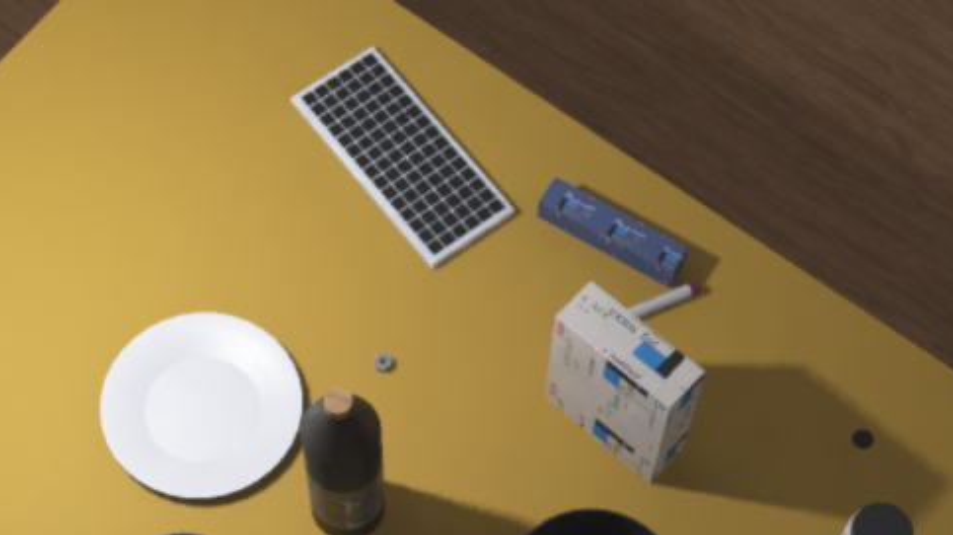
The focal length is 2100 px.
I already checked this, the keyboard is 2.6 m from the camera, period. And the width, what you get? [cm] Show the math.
Depth ≈ 260.0 cm (given)
Endpoints: (365, 187), (439, 125)
Apparent size = √((439 - 365)² + (187 - 125)²) = 97 px
Physical size = depth × apparent size / focal length = 260.0 × 97 / 2100 = 12.0 cm
